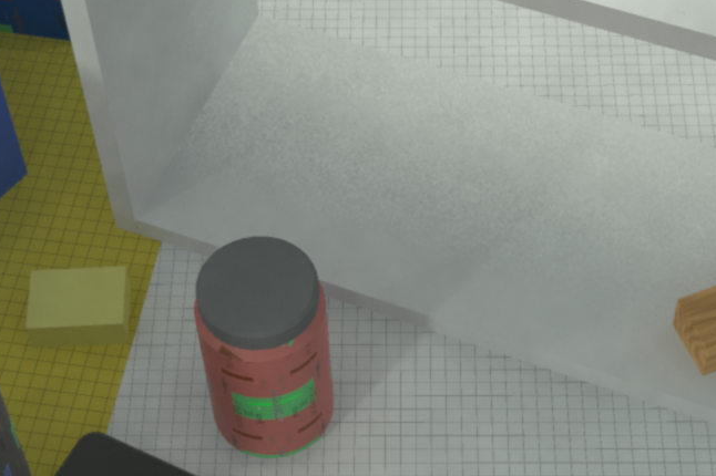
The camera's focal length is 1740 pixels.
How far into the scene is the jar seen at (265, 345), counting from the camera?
Roughly 86 centimetres.
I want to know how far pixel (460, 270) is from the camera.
The camera is 100 centimetres from pixel (460, 270).
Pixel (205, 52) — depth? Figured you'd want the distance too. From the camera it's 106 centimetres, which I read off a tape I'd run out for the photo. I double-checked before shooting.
It's 106 centimetres away.
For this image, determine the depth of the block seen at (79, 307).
The depth is 99 centimetres.
